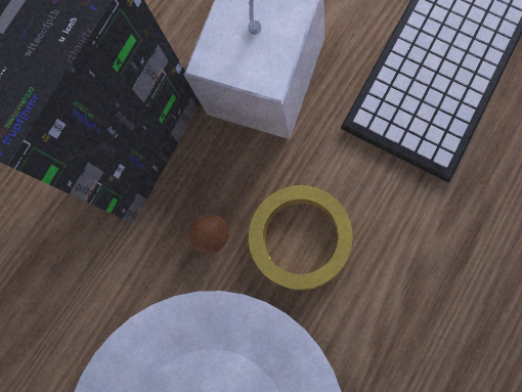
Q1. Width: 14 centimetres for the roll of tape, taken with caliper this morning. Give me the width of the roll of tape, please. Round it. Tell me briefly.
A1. 14 centimetres wide.

